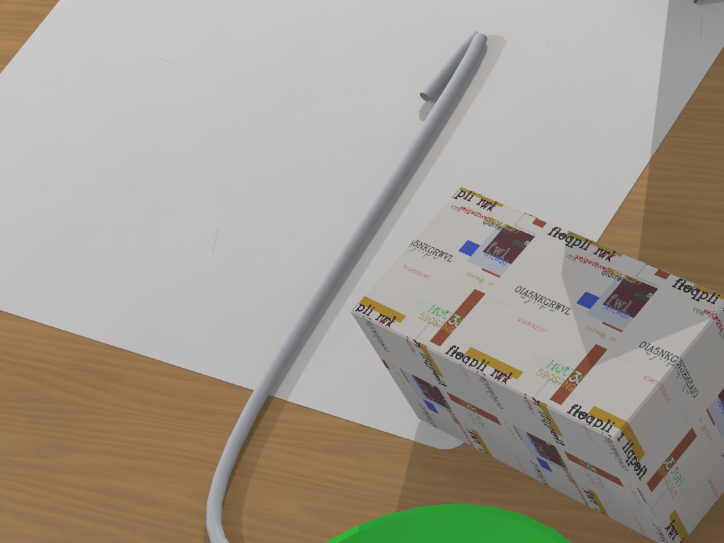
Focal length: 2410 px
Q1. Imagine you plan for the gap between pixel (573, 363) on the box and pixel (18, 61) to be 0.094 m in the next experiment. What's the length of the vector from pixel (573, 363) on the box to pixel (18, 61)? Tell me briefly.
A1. The distance is about 0.459 m.

